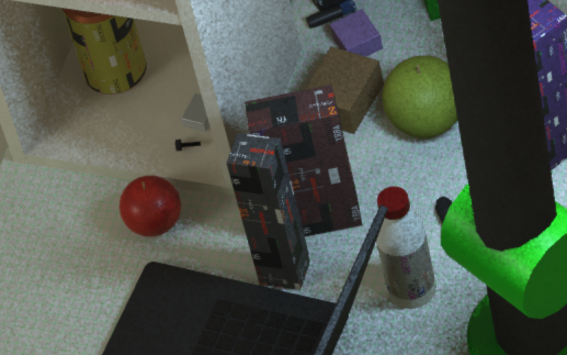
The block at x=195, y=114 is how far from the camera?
11.9 ft.

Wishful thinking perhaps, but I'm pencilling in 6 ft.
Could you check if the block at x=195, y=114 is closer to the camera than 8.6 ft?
No.

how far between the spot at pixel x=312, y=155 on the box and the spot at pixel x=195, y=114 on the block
0.7 ft.

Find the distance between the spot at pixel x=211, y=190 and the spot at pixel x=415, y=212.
0.9 ft.

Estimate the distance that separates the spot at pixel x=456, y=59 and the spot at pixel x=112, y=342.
2 ft.

